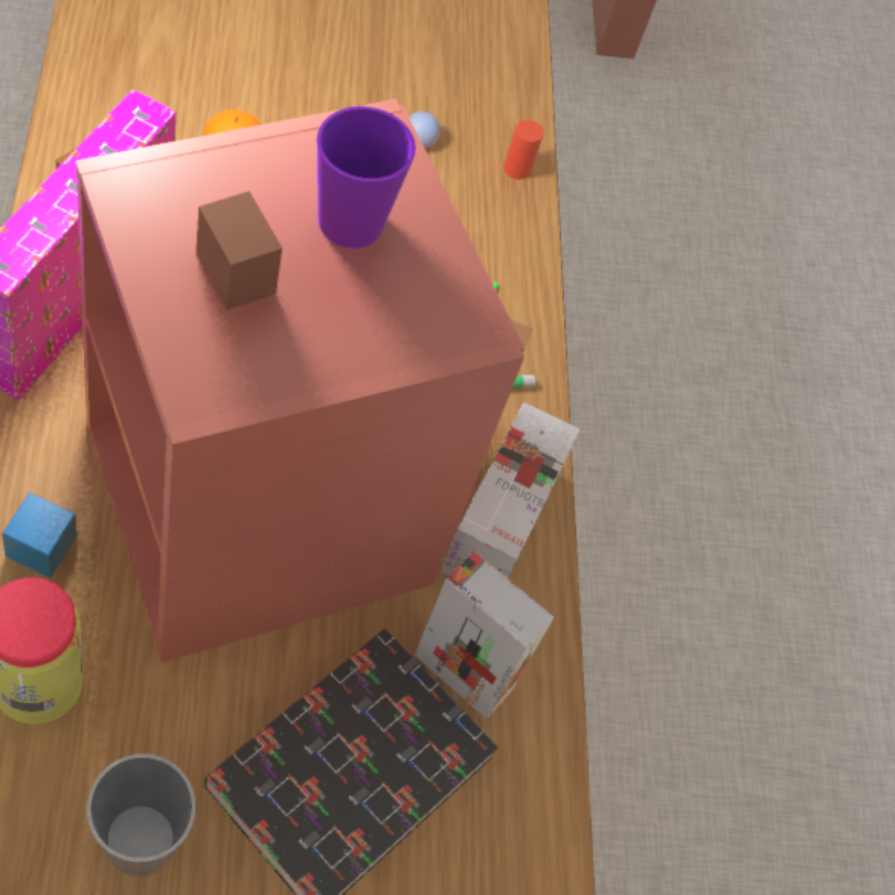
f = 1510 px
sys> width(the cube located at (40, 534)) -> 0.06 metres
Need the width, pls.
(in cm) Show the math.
True size ~ 6.0 cm (your figure)
No estimate is needed, so the answer is 6.0 cm.
